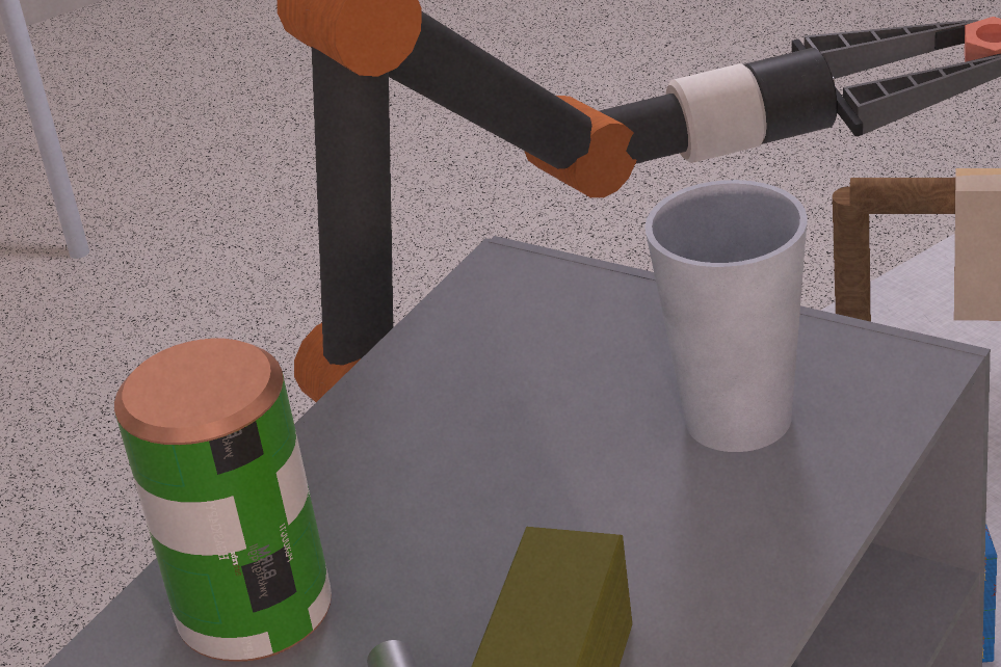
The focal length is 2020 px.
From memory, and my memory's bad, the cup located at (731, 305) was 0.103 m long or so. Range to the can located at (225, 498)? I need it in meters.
0.774 m
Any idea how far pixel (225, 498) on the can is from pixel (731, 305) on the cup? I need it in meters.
0.228 m
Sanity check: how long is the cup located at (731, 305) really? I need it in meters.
0.12 m
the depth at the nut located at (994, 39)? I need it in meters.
1.417 m
